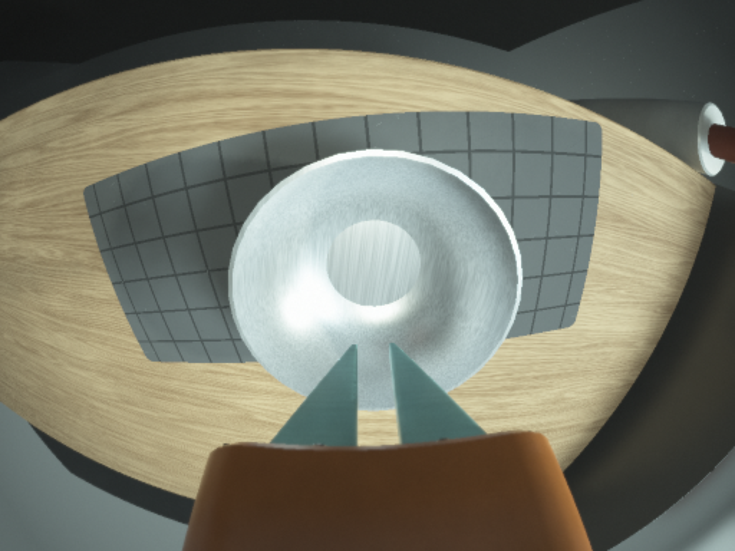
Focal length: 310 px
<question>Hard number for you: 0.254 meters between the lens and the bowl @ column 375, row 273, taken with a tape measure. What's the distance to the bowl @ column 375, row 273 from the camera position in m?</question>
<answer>Using the given value, 0.254 metres.</answer>
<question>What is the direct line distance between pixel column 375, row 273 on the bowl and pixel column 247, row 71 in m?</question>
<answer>It comes to 0.192 metres.</answer>
